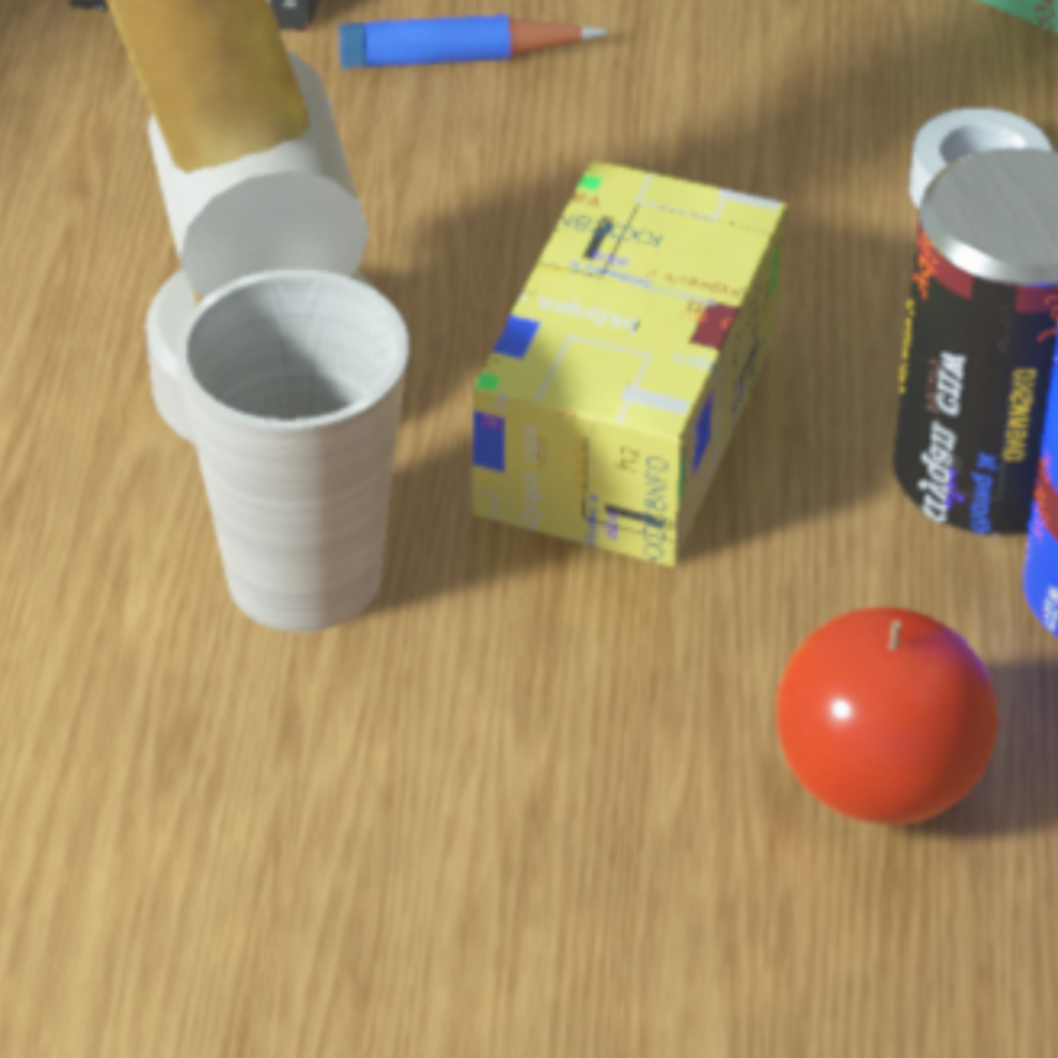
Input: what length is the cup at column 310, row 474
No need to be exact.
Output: The overall length of the cup at column 310, row 474 works out to 12 cm.
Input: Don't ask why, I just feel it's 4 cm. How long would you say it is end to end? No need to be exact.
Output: The span of the cup at column 310, row 474 along its longest direction is 12 cm.
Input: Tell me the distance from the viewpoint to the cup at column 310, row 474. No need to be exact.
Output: The camera sees the cup at column 310, row 474 at a depth of 110 cm.
